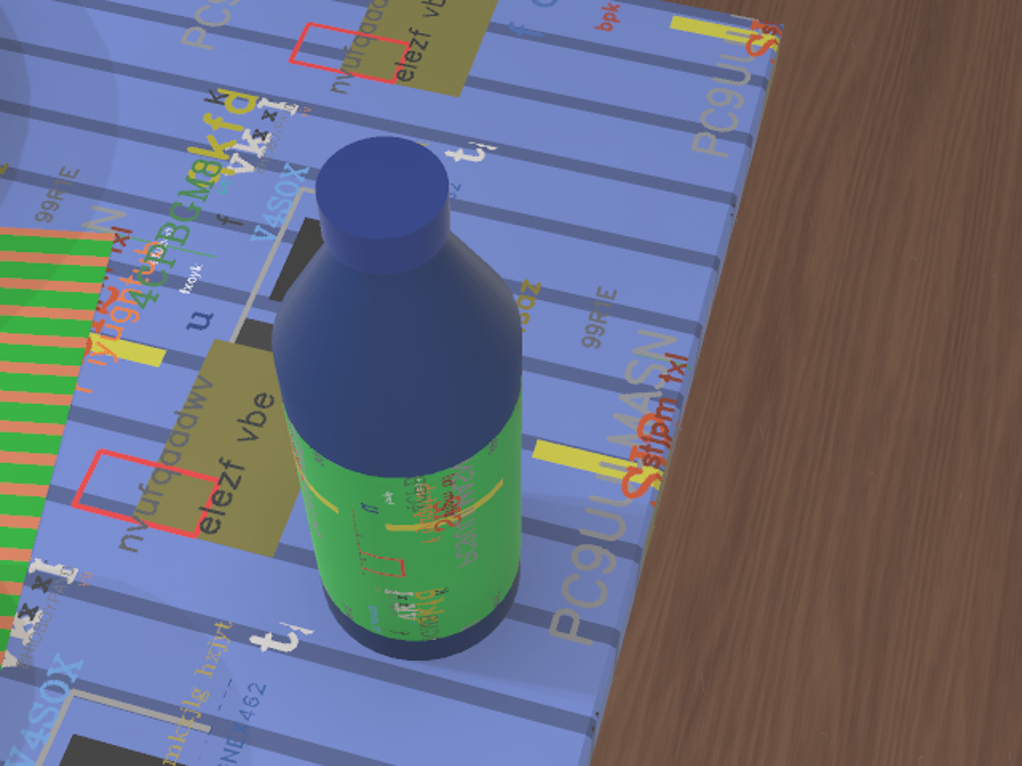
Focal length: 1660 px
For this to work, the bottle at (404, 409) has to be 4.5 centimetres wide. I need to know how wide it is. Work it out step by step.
Distance ≈ 42.1 cm
Opposite edges: (281, 398), (521, 398)
Apparent size = 521 - 281 = 240 px
Real size = distance * apparent size / focal length = 42.1 * 240 / 1660 = 6.1 cm
